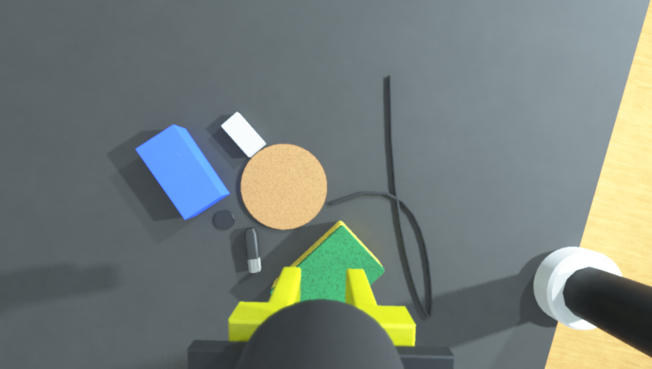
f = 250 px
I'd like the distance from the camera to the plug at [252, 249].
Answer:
27 centimetres
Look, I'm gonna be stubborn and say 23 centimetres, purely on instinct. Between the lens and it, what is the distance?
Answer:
27 centimetres
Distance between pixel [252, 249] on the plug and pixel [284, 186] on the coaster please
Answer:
8 centimetres
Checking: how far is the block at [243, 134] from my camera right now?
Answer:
26 centimetres
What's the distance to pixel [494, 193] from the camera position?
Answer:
29 centimetres
